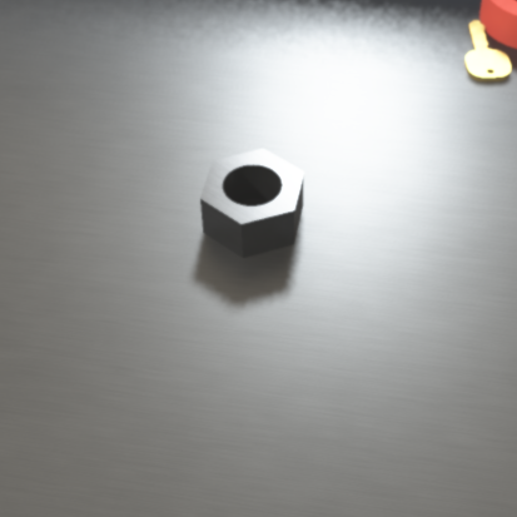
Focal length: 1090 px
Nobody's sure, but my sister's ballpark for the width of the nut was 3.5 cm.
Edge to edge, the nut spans 4.1 cm.
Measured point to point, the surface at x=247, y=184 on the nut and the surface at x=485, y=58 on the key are 14.7 cm apart.
